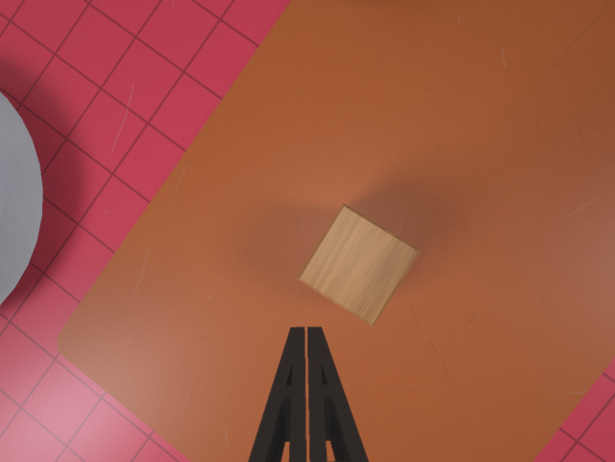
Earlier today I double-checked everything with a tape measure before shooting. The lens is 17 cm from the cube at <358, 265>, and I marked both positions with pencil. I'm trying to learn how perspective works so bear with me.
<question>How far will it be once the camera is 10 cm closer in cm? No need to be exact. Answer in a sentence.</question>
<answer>Going by the figure you gave, it's 7 cm.</answer>
